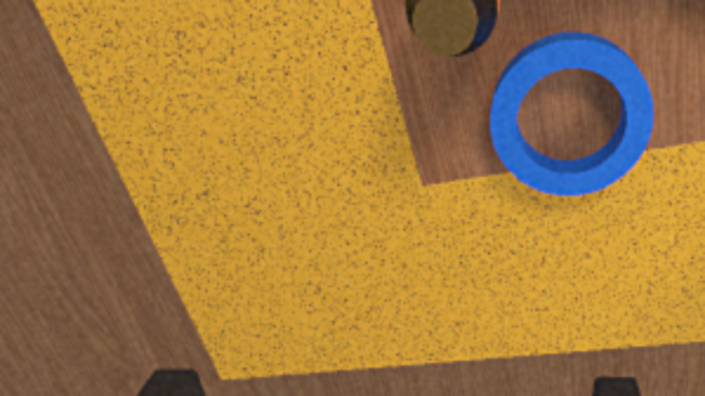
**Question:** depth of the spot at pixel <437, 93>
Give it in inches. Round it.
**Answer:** 17 inches

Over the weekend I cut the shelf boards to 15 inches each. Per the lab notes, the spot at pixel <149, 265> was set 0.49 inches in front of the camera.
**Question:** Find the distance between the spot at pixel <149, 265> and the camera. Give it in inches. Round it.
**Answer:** About 64 inches, going by the photo. Is 0.49 inches a typo?

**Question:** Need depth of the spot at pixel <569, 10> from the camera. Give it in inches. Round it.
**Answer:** 15 inches

